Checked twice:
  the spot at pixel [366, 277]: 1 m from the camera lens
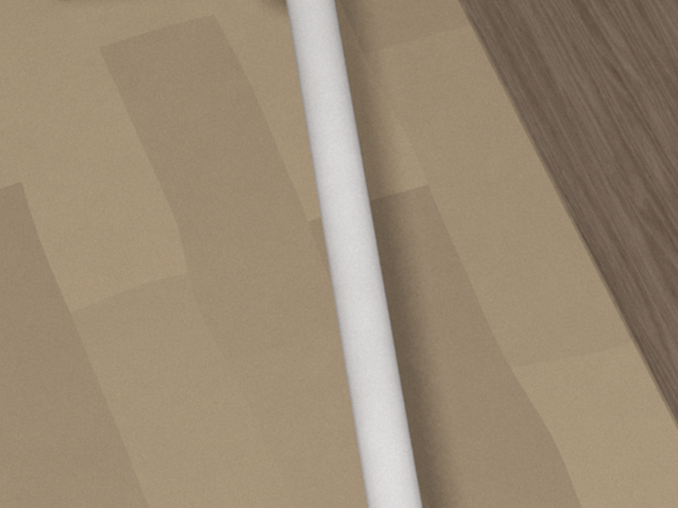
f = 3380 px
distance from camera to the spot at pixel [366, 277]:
1 m.
